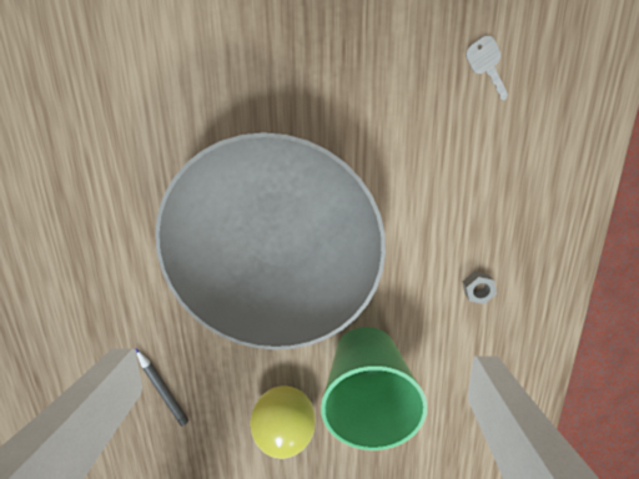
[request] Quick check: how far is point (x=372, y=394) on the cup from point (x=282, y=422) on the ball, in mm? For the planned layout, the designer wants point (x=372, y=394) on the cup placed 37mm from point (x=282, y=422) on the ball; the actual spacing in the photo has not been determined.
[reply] 94
